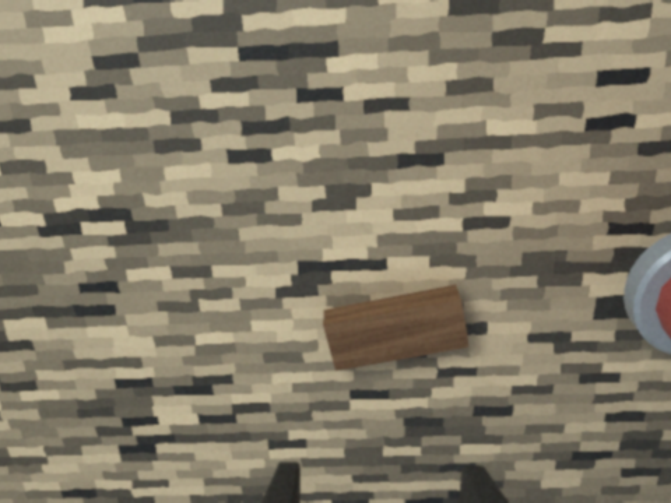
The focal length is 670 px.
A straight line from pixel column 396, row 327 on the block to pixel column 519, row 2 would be 21.5 centimetres long.
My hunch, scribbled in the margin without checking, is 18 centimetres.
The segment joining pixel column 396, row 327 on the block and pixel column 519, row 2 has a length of 21.5 centimetres.
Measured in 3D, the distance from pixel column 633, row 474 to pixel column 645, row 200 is 23 centimetres.
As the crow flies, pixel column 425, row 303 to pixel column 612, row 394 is 16.8 centimetres.
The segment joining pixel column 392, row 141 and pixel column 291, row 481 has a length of 30.9 centimetres.
